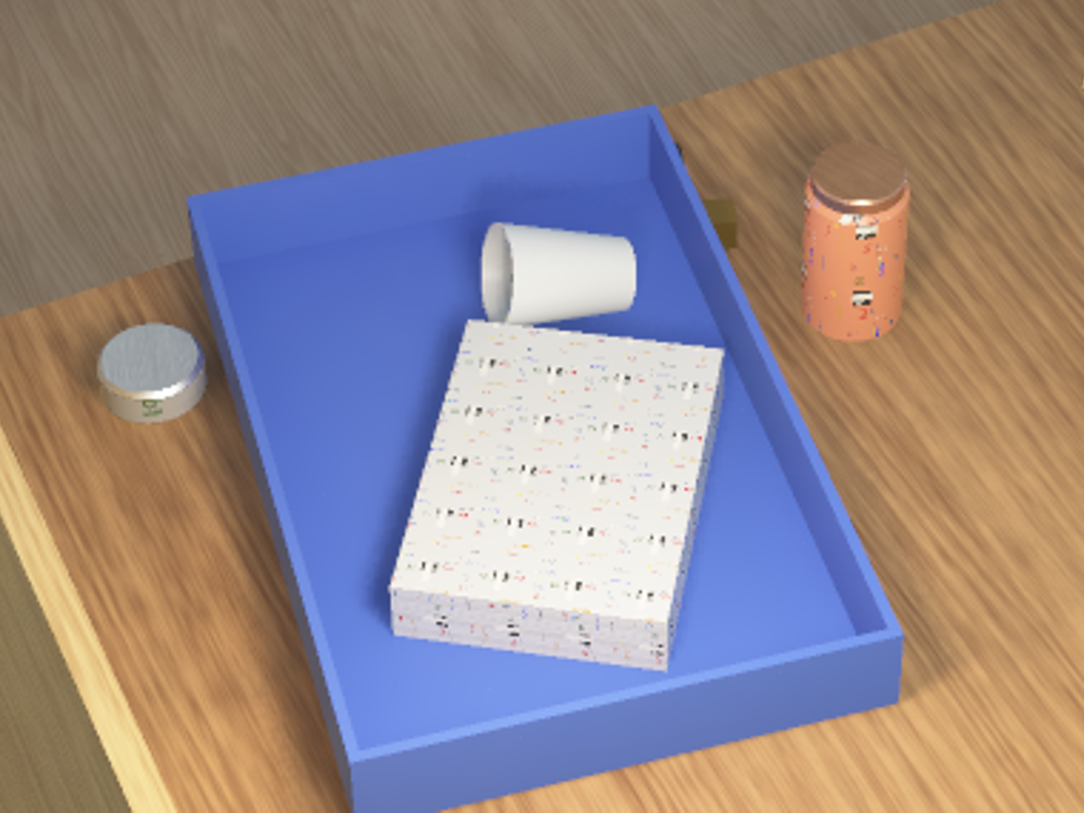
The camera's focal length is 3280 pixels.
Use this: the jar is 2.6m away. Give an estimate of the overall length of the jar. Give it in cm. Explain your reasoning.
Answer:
Distance from the camera ≈ 260.0 cm (from the question)
Edge pixels: (850, 340), (859, 144)
Span in the image = √((859 − 850)² + (340 − 144)²) = 196 px
True span = distance from the camera × span in the image / focal length = 260.0 × 196 / 3280 = 15.5 cm
